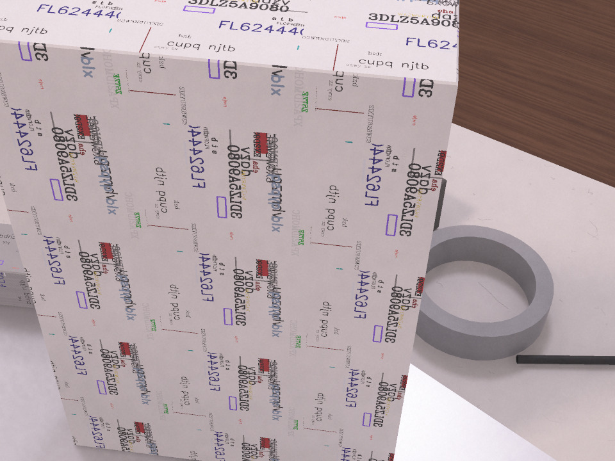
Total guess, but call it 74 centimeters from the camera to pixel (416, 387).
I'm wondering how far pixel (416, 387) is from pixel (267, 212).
22.8 centimeters
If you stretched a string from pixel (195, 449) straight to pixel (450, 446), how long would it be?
It's about 14.8 centimeters.
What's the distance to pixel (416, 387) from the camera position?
I'd estimate 55.7 centimeters.
